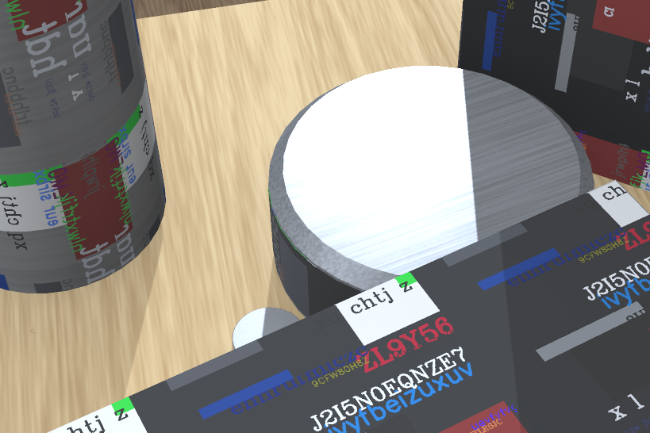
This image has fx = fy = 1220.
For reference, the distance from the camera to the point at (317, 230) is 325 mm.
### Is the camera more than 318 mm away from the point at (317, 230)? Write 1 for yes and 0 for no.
1

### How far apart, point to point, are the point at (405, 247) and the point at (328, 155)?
Straight line: 39 mm.

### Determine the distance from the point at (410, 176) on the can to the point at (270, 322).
58 mm

